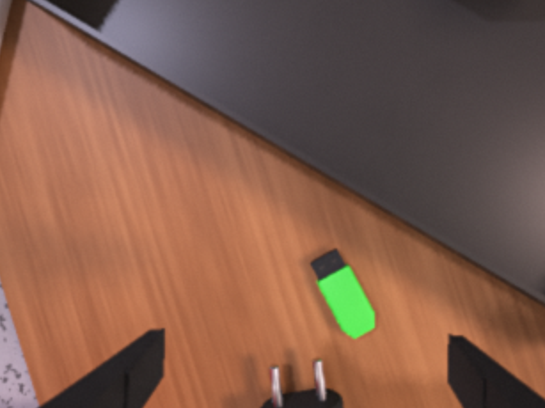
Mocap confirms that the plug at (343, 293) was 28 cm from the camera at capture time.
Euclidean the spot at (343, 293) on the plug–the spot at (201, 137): 13.1 cm
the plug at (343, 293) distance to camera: 28 cm
